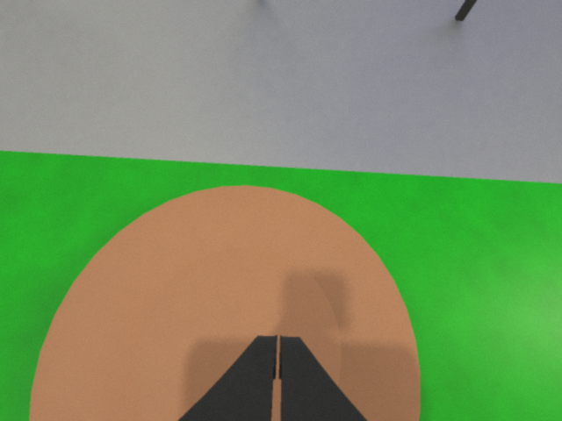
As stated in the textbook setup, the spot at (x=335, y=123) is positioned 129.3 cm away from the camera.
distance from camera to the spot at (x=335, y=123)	129.3 cm
